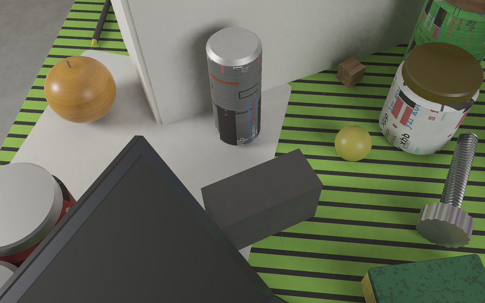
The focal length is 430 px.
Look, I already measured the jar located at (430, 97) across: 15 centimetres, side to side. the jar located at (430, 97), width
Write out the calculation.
Physical size = 15.0 cm (given)
There's nothing to calculate: the width is 15.0 cm.
